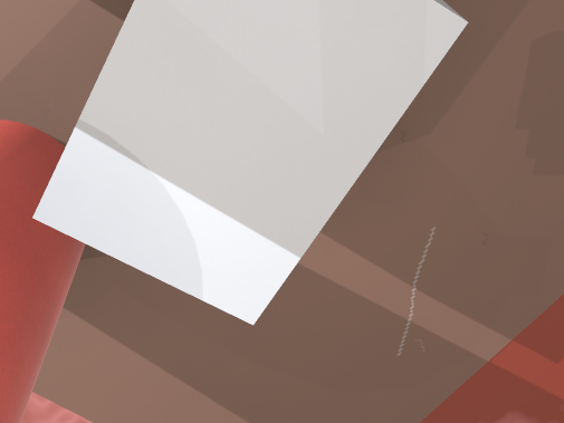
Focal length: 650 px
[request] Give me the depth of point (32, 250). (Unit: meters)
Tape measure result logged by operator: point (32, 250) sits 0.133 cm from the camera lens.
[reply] That 0.133 cm doesn't fit this picture. I'd estimate 0.133 m.
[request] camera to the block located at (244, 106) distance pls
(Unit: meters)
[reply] 0.105 m
